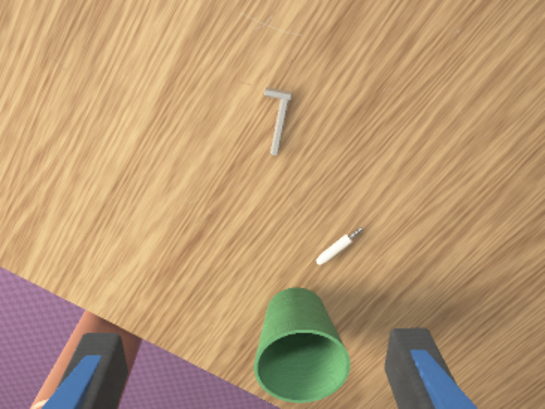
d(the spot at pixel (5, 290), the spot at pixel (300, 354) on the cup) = 120.8 cm
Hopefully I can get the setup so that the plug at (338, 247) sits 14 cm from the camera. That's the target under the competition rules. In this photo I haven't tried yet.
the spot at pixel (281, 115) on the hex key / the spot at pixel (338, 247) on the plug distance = 12.4 cm
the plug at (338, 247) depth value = 40.6 cm
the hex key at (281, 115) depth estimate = 36.5 cm
